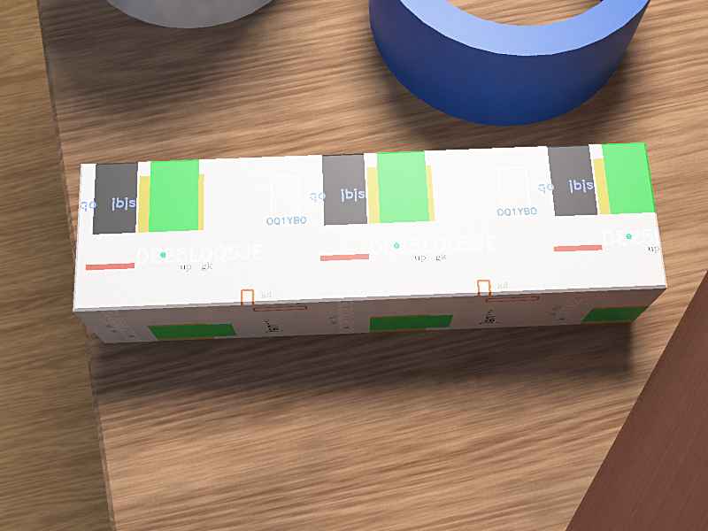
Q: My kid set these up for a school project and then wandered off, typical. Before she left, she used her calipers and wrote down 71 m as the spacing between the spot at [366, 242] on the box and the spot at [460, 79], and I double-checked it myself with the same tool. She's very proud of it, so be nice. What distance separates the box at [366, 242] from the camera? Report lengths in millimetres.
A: 292 millimetres.
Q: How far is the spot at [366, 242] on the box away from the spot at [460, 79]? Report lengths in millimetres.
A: About 71 millimetres, going by the photo. Is 71 m a typo?
